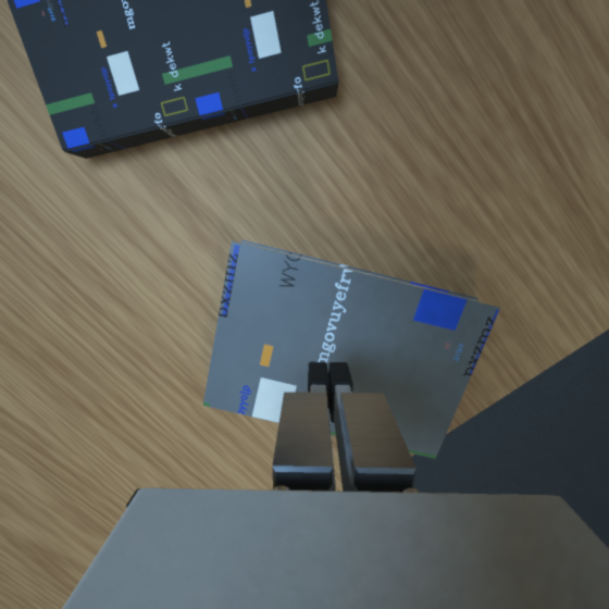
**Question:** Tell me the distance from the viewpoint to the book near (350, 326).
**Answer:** 200 mm

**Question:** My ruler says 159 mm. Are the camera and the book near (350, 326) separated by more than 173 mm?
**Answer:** nope

